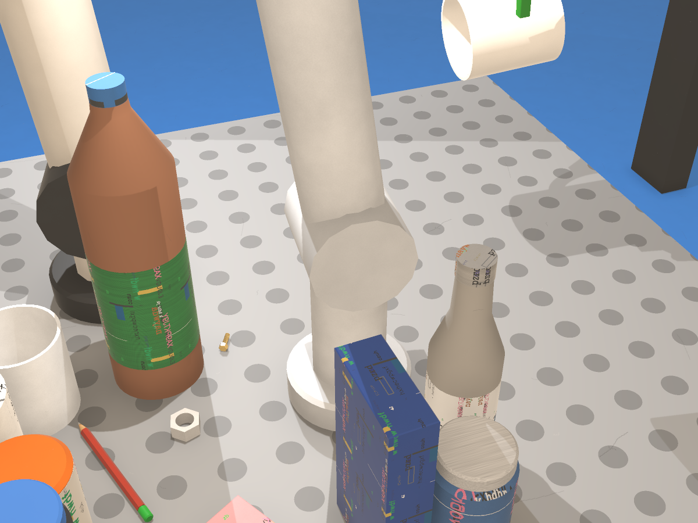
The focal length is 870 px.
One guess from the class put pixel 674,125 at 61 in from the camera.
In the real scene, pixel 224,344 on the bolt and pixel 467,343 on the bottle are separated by 12 in, point to point.
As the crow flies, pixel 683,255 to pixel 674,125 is 63 in.
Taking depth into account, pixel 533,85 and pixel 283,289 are 95 in apart.
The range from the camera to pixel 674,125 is 97 in.
